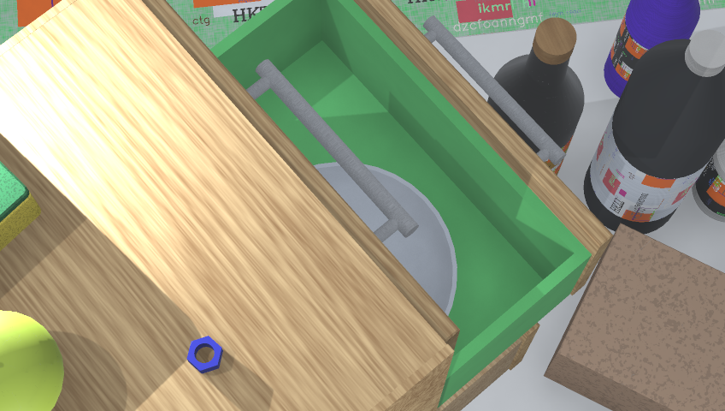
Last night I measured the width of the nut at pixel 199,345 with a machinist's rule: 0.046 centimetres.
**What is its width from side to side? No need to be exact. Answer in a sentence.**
0.046 centimetres can't be right. It looks like about 2 centimetres.

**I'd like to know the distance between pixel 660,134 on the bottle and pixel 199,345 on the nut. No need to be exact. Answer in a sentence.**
I'd say 49 centimetres.

